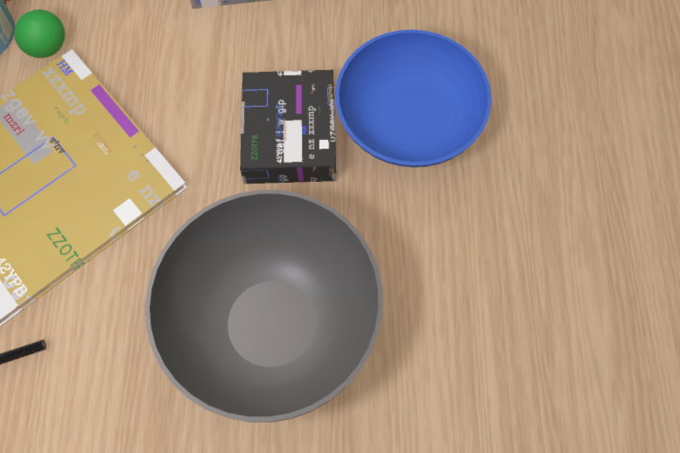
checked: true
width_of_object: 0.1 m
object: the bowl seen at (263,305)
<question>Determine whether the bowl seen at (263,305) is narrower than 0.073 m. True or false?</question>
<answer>false</answer>
